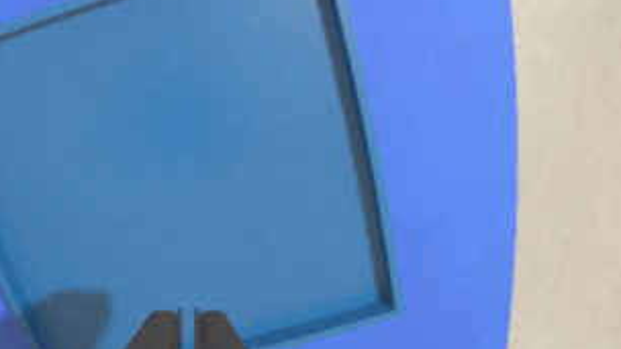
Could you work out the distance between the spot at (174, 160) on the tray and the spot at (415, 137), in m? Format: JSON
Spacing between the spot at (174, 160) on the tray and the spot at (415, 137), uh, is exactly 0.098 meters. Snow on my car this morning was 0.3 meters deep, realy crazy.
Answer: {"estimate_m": 0.098}
